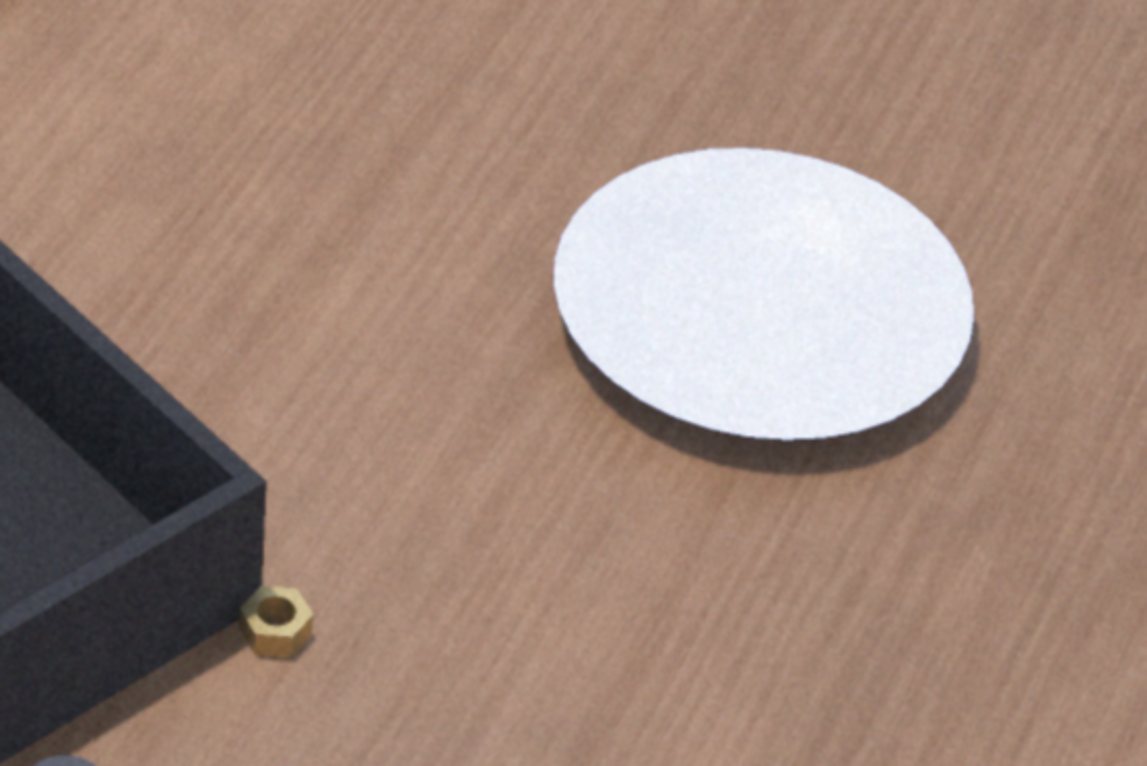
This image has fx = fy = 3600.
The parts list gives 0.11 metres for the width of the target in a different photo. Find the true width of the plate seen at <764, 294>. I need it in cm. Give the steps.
Depth ≈ 159.6 cm
Endpoints: (558, 293), (970, 293)
Size in the image = 970 - 558 = 412 px
Physical size = depth × size in the image / focal length = 159.6 × 412 / 3600 = 18.3 cm
